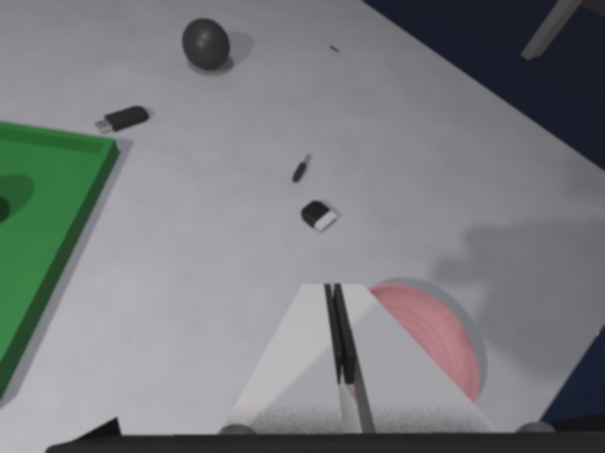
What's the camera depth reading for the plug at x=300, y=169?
35.8 cm
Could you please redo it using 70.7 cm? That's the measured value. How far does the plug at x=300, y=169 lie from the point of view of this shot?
70.7 cm
